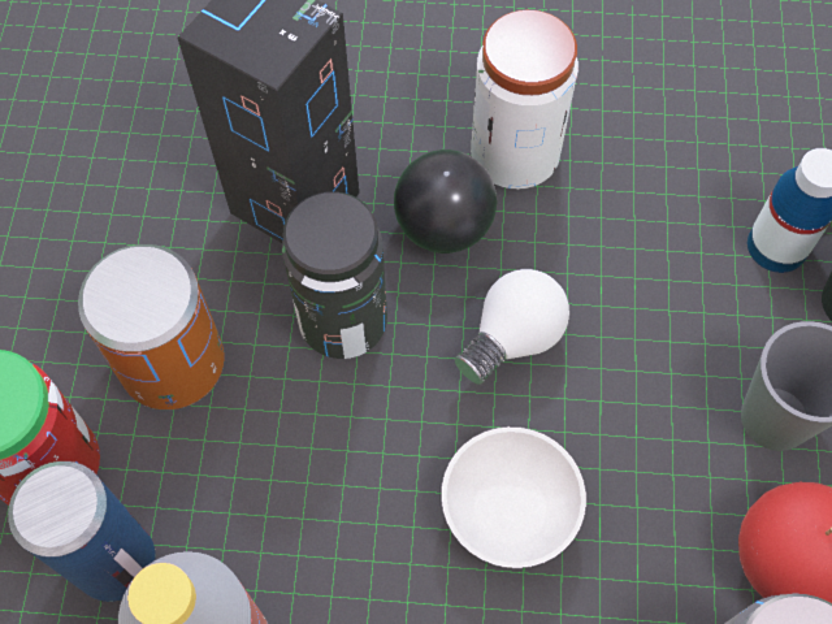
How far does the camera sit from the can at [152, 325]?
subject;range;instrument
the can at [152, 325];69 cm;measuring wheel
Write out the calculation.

Distance from the camera = 69.0 cm (your figure)
There's nothing to calculate: the depth is 69.0 cm.
